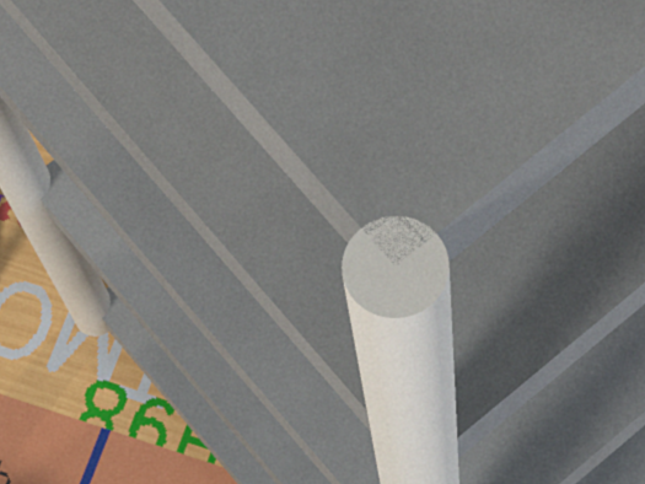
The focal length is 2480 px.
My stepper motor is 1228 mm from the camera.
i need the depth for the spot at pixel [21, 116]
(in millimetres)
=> roughly 666 mm
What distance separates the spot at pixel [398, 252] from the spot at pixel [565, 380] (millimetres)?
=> roughly 268 mm
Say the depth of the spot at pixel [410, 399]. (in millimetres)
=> roughly 405 mm
